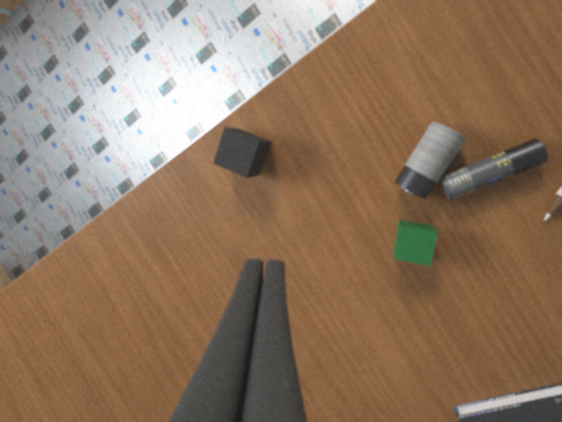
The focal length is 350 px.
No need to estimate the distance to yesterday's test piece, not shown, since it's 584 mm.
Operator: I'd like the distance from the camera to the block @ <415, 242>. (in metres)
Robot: Depth: 0.255 m.
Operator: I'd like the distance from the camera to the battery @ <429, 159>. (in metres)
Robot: About 0.244 m from the camera.
